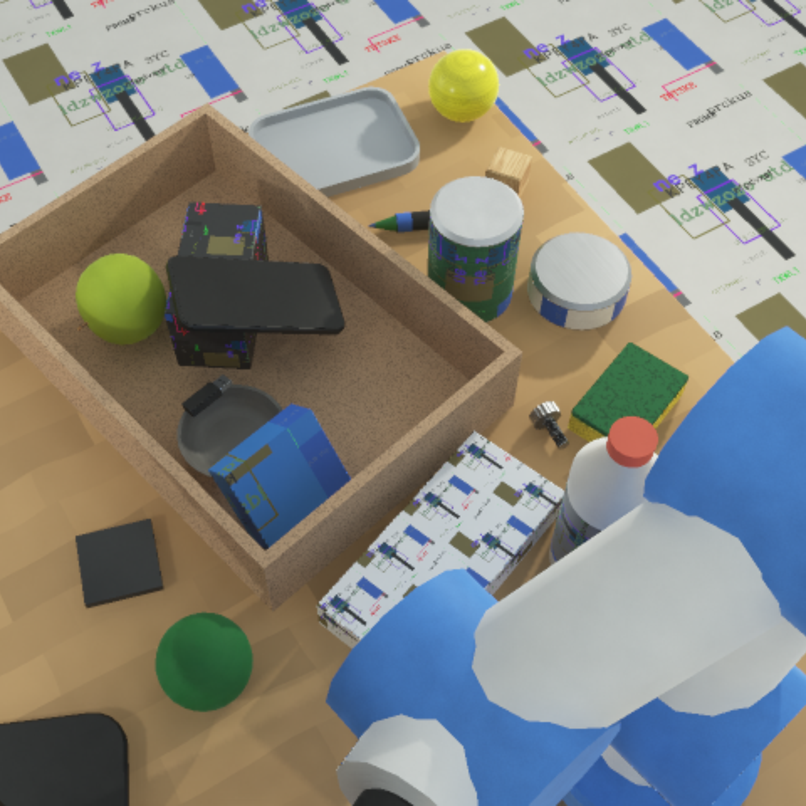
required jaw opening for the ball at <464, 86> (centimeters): 6
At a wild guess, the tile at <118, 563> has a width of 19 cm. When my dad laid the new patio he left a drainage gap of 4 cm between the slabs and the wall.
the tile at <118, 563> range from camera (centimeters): 87
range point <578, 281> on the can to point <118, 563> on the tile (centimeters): 44
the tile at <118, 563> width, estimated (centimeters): 6
